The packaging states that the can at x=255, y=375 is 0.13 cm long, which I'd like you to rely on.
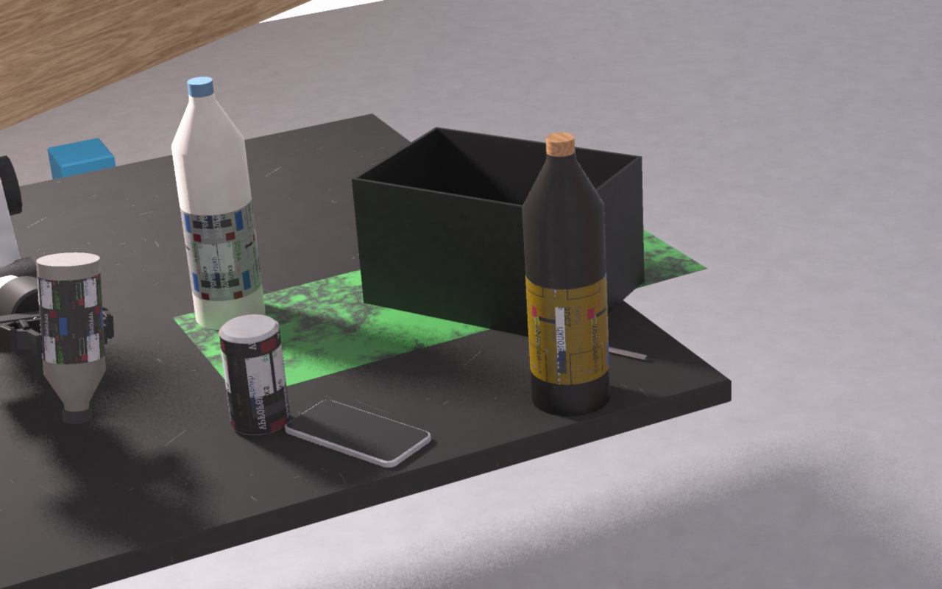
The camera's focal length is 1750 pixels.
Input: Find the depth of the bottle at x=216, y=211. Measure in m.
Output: Roughly 2.11 m from the viewpoint.
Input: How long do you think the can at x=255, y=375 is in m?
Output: That 0.13 cm doesn't fit this picture. I'd estimate 0.13 m.
